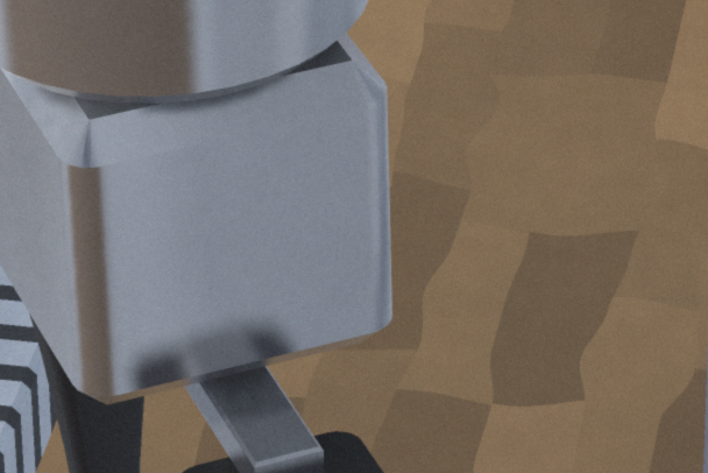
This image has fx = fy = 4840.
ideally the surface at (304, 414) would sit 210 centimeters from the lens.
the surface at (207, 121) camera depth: 64.6 centimeters
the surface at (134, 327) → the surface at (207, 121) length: 3.1 centimeters
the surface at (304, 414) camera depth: 246.8 centimeters
